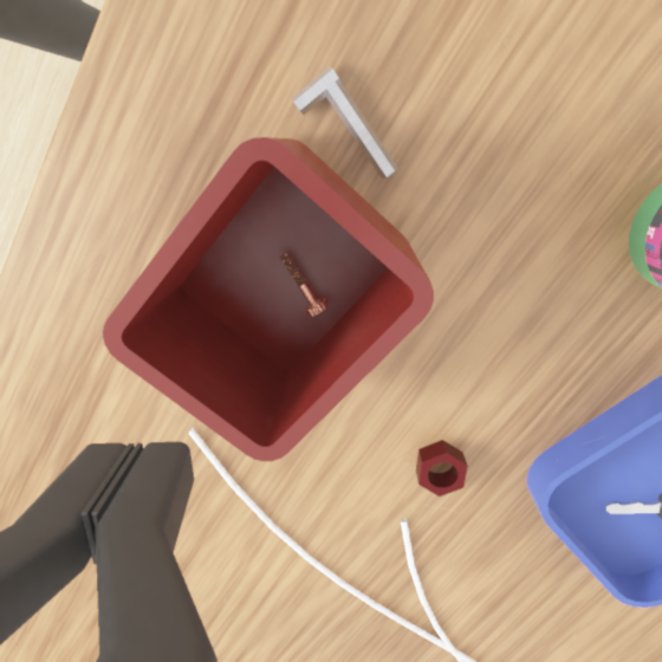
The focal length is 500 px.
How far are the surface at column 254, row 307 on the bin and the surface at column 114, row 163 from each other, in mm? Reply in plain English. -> Somewhere around 96 mm.
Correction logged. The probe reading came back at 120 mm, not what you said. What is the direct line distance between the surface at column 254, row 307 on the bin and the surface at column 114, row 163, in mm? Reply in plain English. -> 120 mm, as you mentioned.
